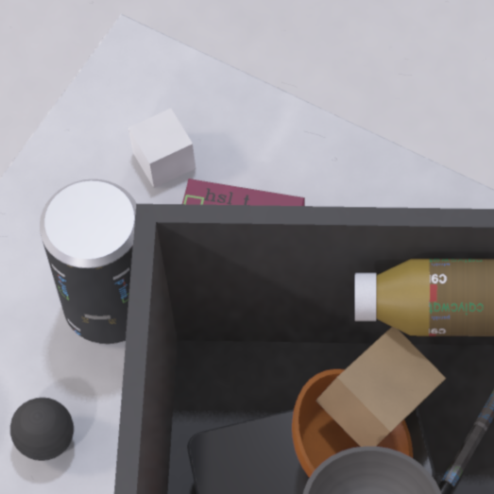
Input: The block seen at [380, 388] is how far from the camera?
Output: roughly 119.5 cm
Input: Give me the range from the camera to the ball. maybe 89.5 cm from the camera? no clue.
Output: roughly 127.4 cm
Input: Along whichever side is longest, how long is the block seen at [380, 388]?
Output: roughly 6.9 cm
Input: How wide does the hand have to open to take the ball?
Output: roughly 4.2 cm
